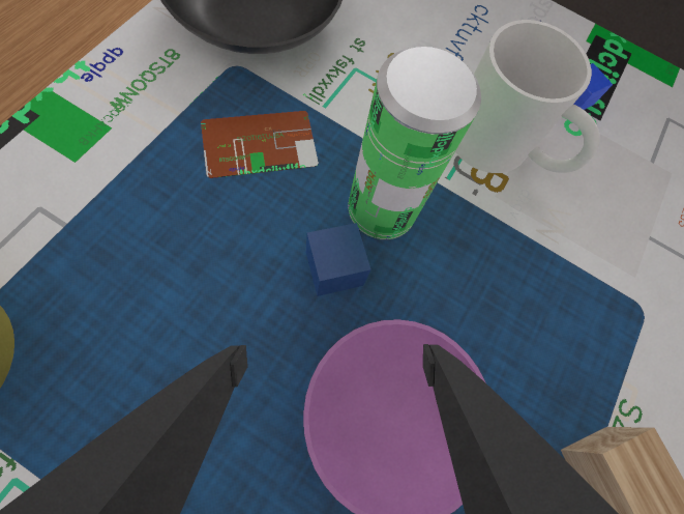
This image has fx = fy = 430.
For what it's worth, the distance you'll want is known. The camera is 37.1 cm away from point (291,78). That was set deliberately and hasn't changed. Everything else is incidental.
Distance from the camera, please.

37.1 cm

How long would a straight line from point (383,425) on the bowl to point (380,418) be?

0.5 cm

